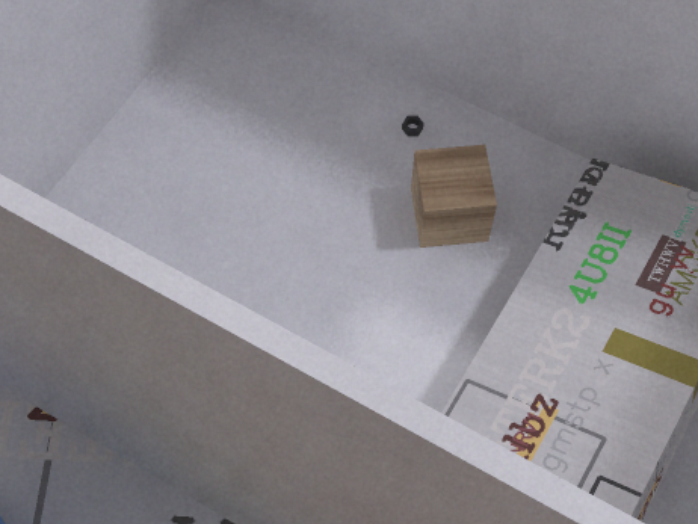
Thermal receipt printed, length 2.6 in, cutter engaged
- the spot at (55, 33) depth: 20.3 in
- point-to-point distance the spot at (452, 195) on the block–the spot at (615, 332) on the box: 4 in
